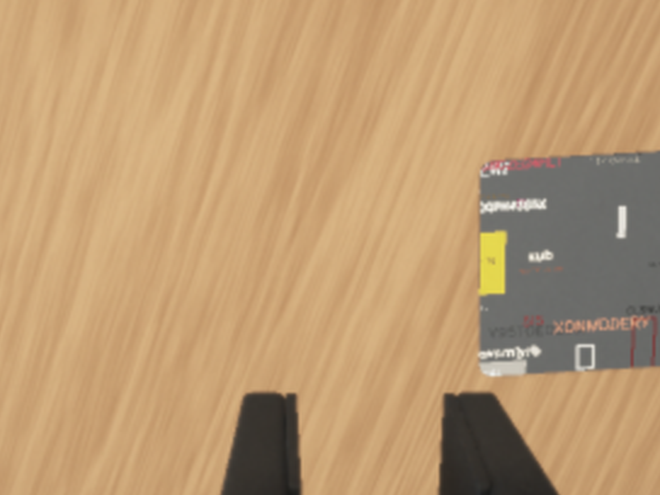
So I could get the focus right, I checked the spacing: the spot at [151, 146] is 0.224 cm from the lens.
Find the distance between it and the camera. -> About 0.224m, going by the photo. Is 0.224 cm a typo?
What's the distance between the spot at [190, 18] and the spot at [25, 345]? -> approximately 0.088m
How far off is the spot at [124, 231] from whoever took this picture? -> approximately 0.229m
